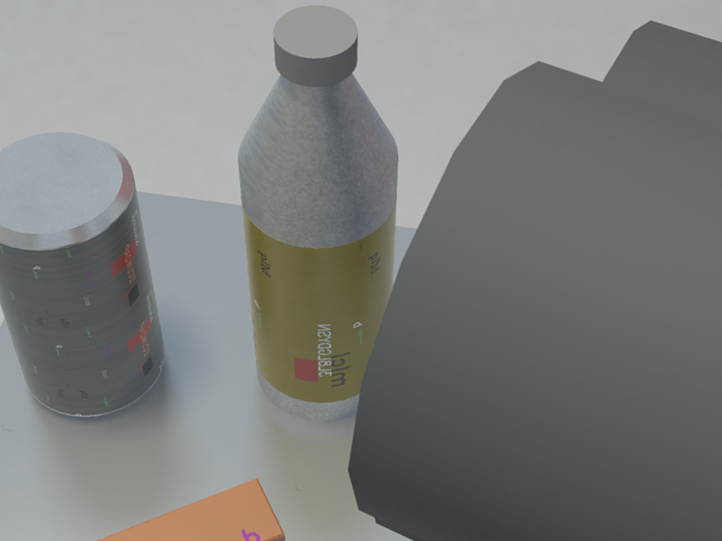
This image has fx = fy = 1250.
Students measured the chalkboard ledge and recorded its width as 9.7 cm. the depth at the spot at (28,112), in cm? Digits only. 198.8
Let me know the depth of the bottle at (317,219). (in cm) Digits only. 47.1
